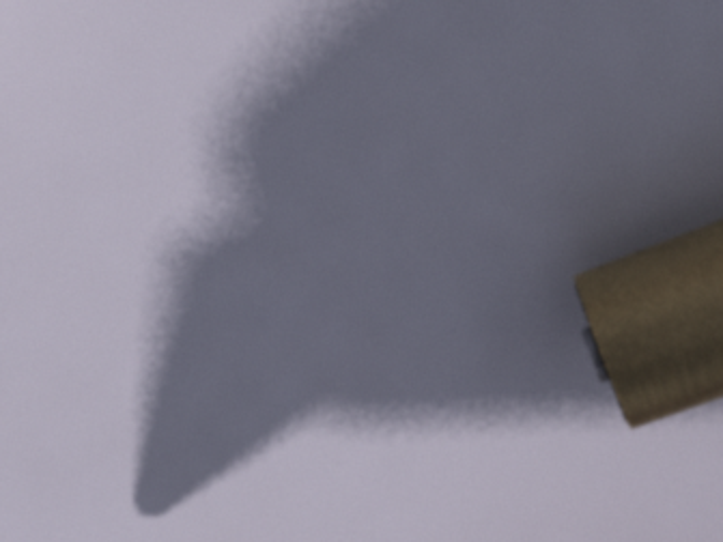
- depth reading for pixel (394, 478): 5.9 inches
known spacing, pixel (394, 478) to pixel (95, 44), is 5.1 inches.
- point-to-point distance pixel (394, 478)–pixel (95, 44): 5.1 inches
